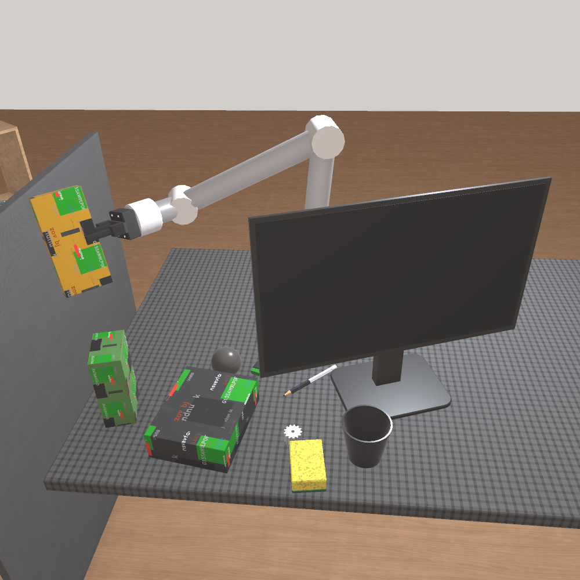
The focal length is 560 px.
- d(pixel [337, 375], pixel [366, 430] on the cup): 18 cm
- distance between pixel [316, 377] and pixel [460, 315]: 33 cm
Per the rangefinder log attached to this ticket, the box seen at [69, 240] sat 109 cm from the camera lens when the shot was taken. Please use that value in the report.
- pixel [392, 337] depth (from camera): 111 cm
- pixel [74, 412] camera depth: 148 cm
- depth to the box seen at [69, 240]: 109 cm
